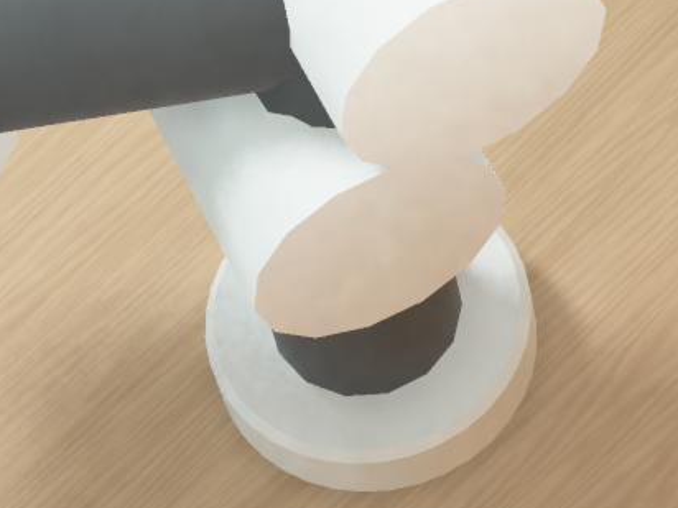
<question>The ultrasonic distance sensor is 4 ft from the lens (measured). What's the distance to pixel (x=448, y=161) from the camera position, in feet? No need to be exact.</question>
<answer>4</answer>
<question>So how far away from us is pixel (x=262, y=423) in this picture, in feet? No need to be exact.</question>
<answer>5</answer>
